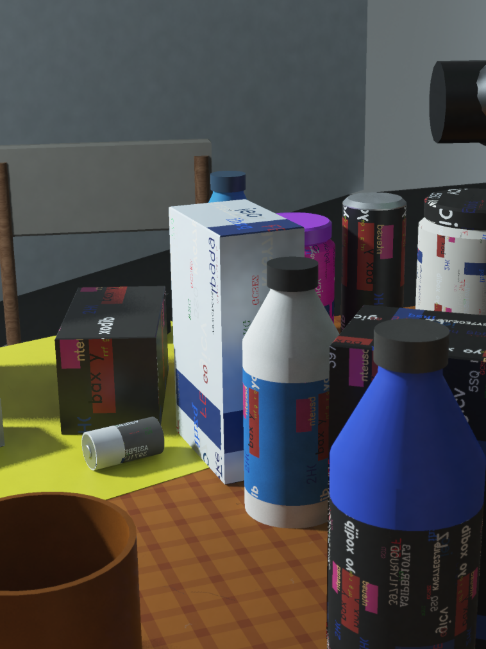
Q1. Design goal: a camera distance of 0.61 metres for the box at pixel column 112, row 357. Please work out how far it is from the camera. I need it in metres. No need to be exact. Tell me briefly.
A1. Roughly 0.78 metres from the viewpoint.

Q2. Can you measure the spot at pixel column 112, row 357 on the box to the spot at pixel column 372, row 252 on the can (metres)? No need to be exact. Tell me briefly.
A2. approx 0.25 metres

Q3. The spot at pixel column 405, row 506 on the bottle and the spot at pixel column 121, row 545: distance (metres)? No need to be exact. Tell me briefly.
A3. The distance is about 0.13 metres.

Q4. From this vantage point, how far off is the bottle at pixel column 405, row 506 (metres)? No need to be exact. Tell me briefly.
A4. 0.43 metres from the camera.

